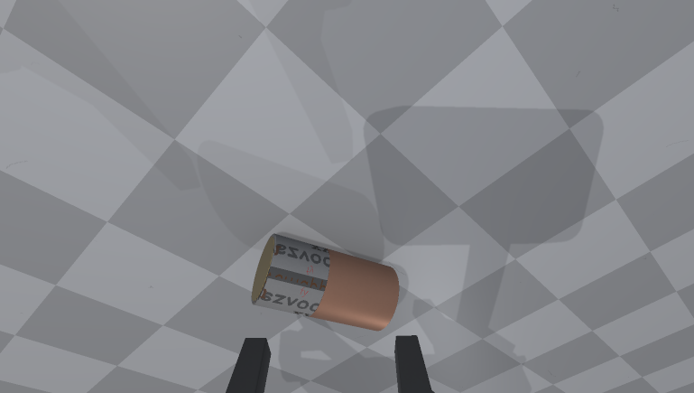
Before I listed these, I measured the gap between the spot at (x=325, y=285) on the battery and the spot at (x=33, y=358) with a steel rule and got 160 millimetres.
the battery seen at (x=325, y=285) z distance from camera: 131 millimetres
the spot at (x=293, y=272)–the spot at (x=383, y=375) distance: 129 millimetres
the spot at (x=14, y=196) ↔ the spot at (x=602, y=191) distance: 209 millimetres
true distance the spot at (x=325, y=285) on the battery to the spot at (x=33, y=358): 160 millimetres
